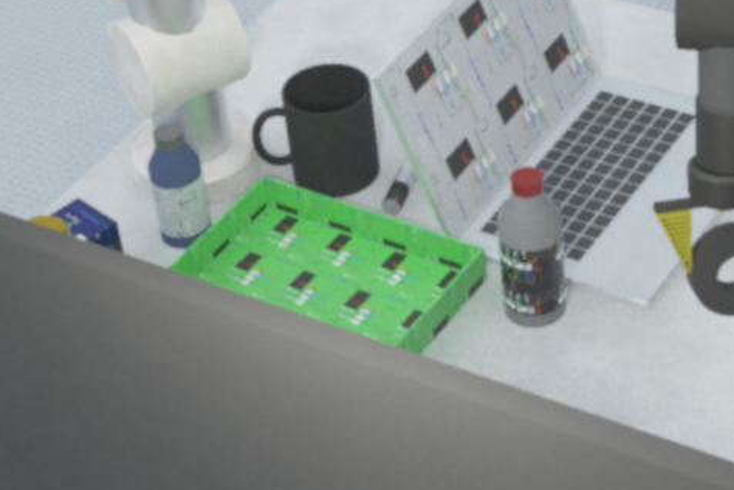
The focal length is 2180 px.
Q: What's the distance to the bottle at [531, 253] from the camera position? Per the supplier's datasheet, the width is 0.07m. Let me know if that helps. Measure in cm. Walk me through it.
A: True size = 7.0 cm, as given
Edges: (499, 249), (562, 245)
Size in pixels = √((562 - 499)² + (249 - 245)²) = 63 px
Distance from the camera = focal length · true size / size in pixels = 2180 · 7.0 / 63 = 242.2 cm
